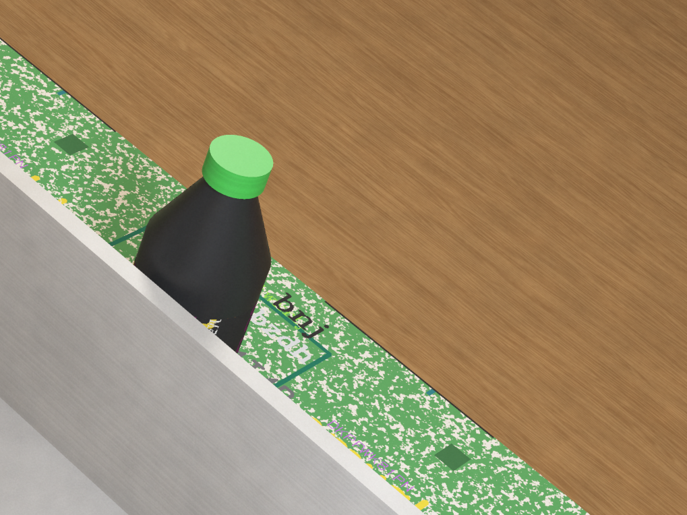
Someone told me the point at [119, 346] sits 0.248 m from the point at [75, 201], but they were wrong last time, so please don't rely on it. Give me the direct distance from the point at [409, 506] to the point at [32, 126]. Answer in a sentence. A straight line from the point at [409, 506] to the point at [32, 126] would be 0.425 m long.
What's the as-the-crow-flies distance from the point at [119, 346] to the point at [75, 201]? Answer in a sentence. In the real scene, the point at [119, 346] and the point at [75, 201] are separated by 0.227 m, point to point.
